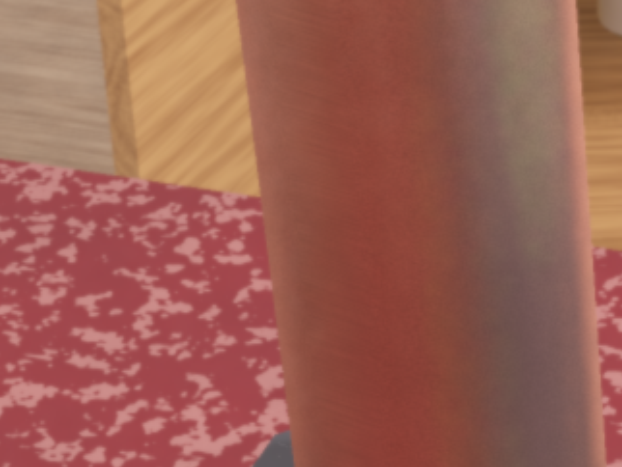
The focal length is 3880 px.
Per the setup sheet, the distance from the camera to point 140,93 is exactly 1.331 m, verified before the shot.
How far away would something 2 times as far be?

2.662 m

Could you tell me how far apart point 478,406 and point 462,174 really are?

0.043 m

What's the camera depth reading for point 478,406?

0.594 m

